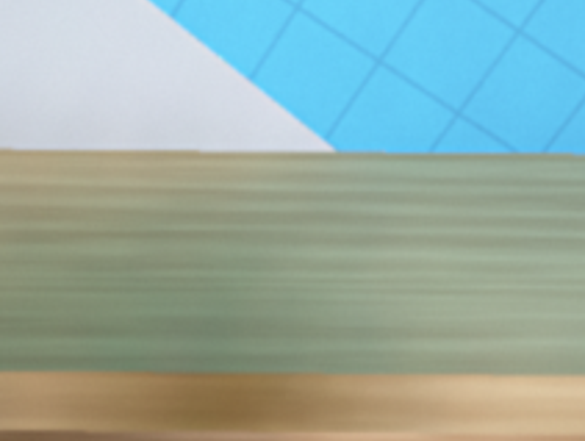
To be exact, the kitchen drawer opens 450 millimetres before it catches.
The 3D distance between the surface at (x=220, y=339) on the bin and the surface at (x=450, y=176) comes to 70 millimetres.
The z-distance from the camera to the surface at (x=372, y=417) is 103 millimetres.
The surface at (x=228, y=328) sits 110 millimetres from the camera.
